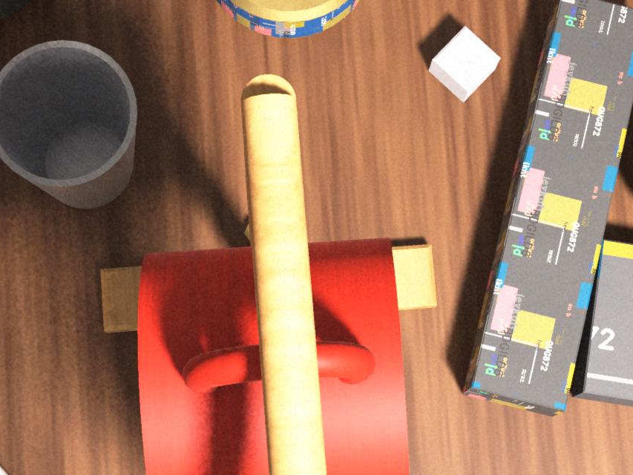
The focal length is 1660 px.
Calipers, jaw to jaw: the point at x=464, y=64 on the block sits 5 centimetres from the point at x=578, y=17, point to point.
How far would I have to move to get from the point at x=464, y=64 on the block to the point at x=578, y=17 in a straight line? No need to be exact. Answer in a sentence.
The 3D distance between the point at x=464, y=64 on the block and the point at x=578, y=17 comes to 5 centimetres.

